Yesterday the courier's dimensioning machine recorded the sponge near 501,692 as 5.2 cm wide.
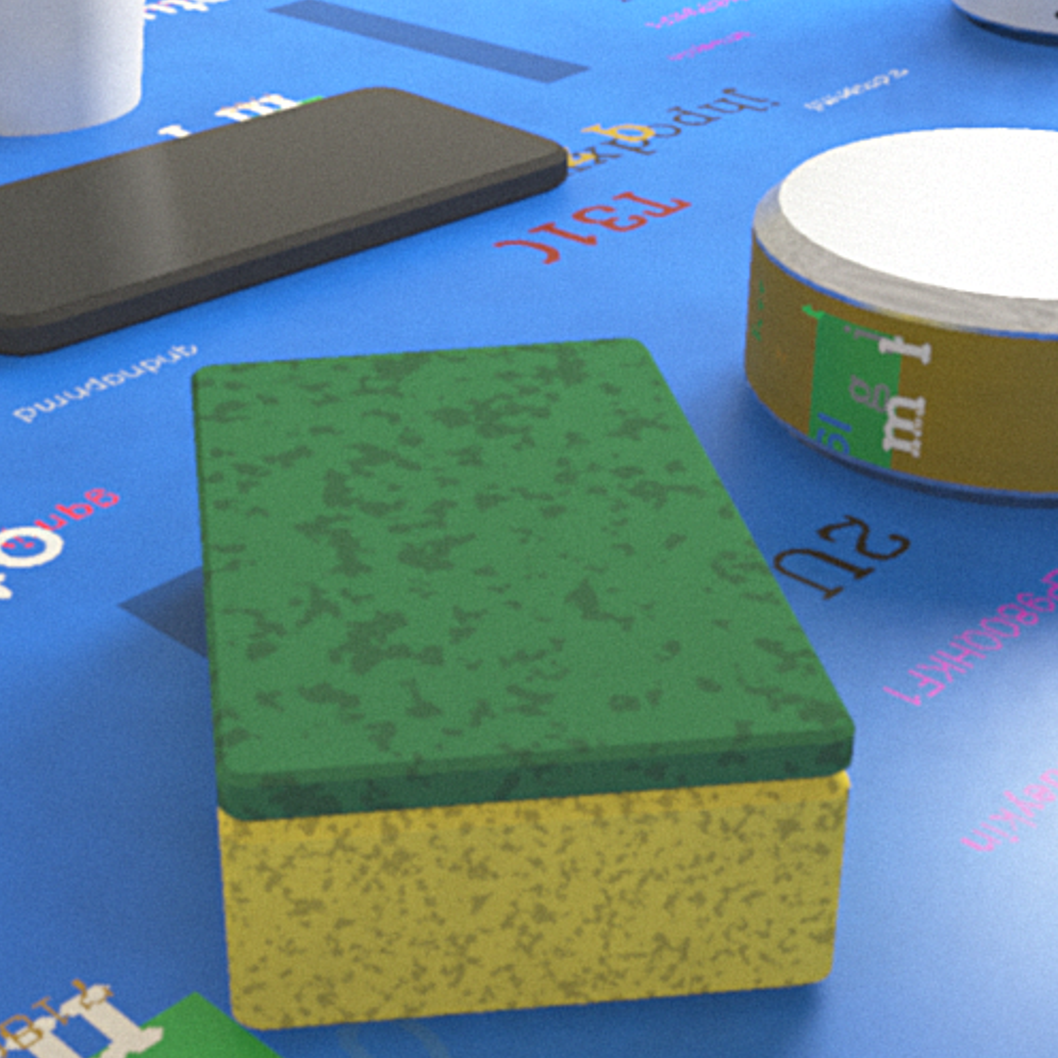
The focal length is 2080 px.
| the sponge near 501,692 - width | 5.2 cm |
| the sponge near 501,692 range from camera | 17.6 cm |
